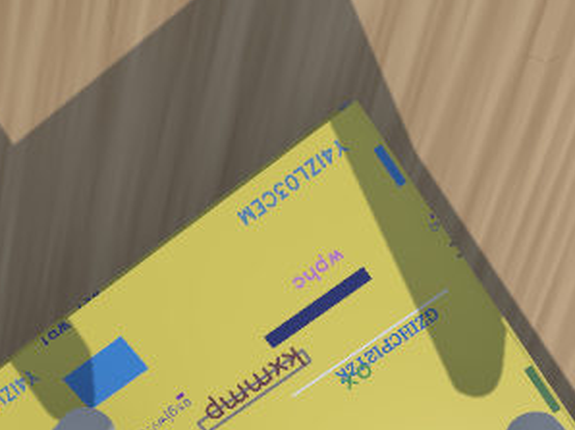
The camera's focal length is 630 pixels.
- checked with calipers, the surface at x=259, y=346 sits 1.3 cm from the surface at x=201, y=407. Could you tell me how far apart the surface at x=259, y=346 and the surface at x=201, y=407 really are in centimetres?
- 1.3 cm
